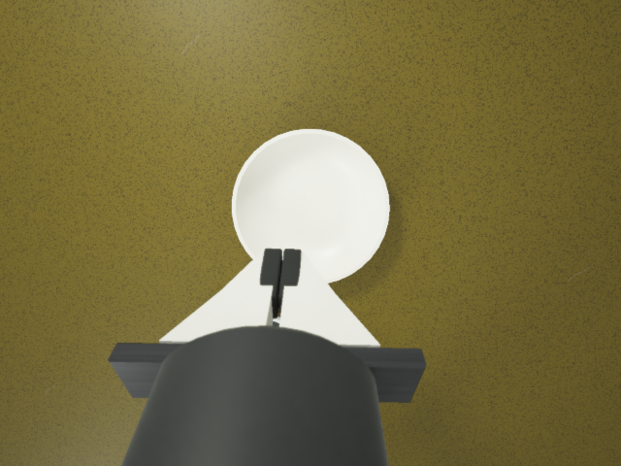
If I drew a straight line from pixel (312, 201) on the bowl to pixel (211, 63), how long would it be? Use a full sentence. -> The straight-line distance between pixel (312, 201) on the bowl and pixel (211, 63) is 133mm.
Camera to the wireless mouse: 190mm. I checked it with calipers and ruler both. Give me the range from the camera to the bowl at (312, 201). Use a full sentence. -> The z-distance from the camera to the bowl at (312, 201) is 270mm.
